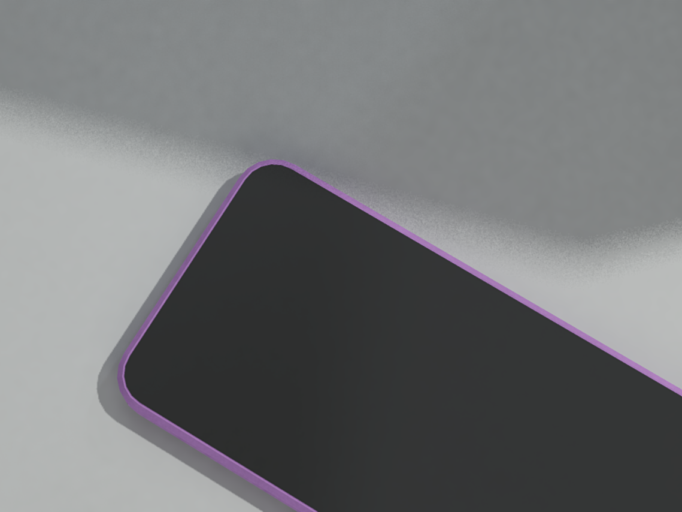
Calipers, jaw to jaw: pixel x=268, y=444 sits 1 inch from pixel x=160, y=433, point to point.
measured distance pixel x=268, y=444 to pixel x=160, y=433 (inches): 1
